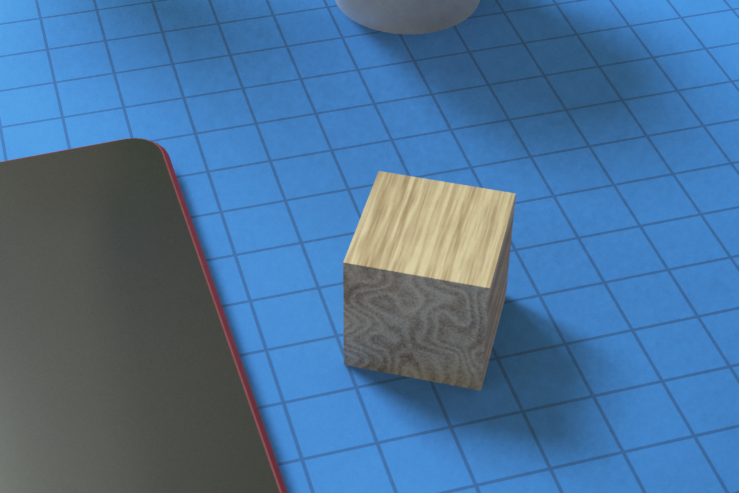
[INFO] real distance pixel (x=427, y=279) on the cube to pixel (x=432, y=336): 0.02 m
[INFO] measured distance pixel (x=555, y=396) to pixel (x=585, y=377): 0.01 m
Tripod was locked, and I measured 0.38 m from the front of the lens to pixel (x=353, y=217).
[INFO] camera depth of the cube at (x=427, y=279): 0.32 m
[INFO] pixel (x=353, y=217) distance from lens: 0.38 m
